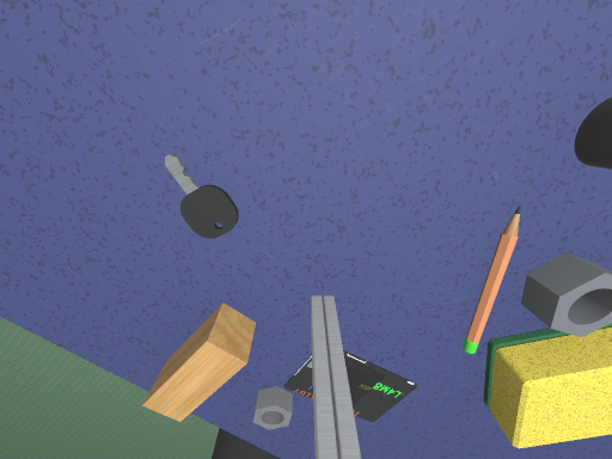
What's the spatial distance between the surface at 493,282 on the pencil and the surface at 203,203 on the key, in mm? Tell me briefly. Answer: Around 163 millimetres, point to point.
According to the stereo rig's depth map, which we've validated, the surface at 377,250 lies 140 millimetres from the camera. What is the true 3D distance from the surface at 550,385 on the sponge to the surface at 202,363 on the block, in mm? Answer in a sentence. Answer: I get 196 millimetres.
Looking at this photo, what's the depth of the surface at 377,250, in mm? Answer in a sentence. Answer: That's given as 140 millimetres.
